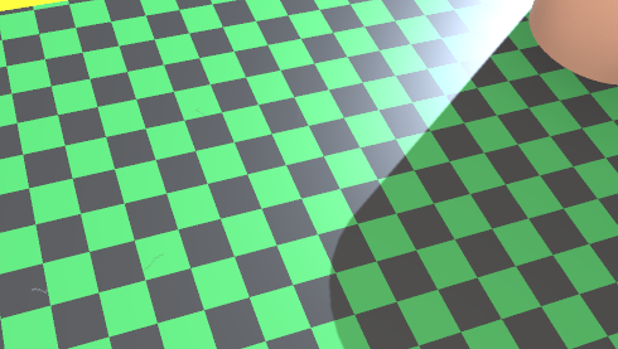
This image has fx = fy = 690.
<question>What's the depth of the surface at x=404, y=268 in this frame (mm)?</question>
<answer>Roughly 188 millimetres</answer>
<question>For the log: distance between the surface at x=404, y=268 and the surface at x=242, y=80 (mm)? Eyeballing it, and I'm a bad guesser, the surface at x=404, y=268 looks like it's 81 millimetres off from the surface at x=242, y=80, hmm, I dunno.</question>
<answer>Roughly 77 millimetres</answer>
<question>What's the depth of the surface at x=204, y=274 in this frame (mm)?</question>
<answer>Roughly 178 millimetres</answer>
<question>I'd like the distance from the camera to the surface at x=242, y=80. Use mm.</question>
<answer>Roughly 218 millimetres</answer>
